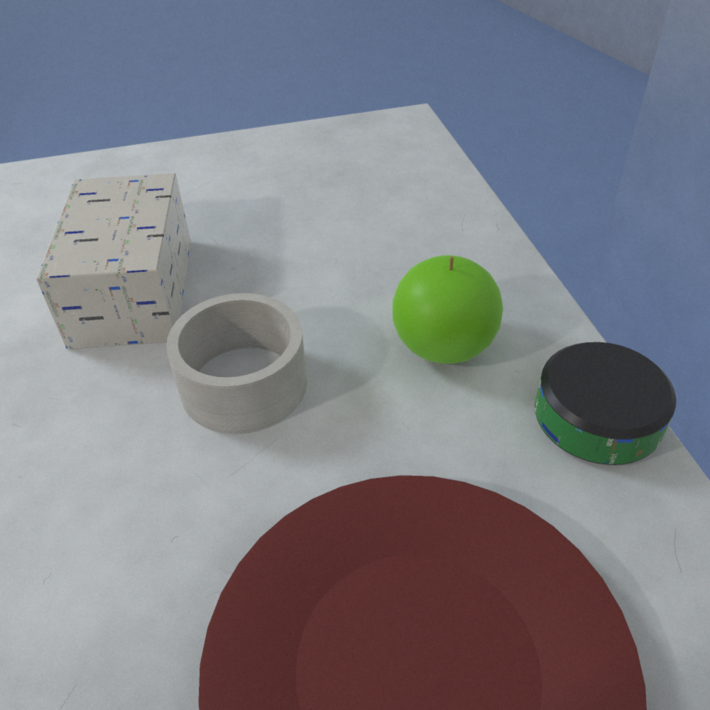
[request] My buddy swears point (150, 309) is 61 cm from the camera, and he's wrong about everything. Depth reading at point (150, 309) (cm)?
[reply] 51.9 cm
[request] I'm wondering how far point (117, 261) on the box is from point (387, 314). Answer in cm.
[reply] 20.7 cm
